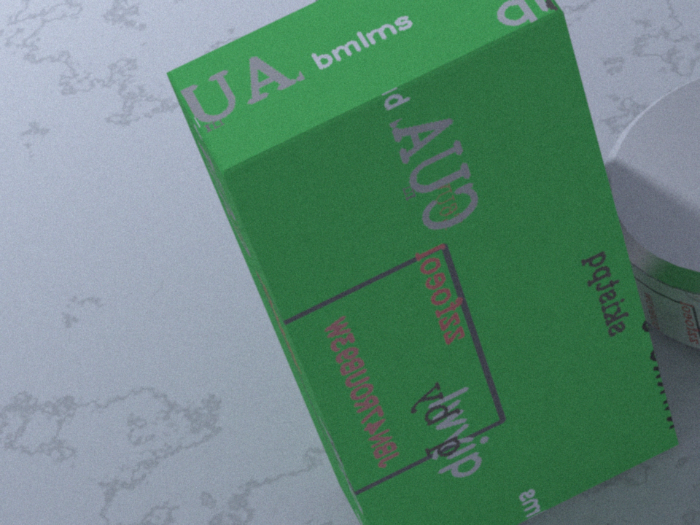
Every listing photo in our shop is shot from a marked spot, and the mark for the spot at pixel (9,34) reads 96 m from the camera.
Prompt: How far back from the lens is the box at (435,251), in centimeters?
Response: 69.6 centimeters

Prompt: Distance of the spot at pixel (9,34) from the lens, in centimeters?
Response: Roughly 96 centimeters. The 96 m figure must have the wrong number or unit.

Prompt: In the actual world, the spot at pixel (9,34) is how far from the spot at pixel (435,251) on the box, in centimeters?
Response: 30.4 centimeters

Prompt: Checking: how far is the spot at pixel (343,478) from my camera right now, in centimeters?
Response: 76.5 centimeters

